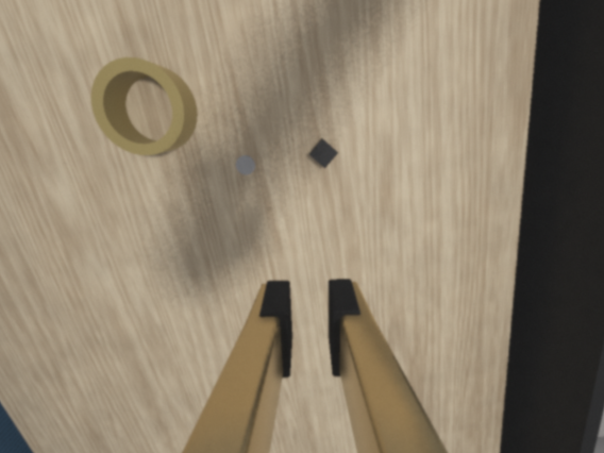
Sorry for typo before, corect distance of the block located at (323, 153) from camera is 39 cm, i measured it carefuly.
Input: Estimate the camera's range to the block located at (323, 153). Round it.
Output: The stated value is 39 cm.
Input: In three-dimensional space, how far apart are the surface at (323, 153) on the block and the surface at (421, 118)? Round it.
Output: I get 14 cm.
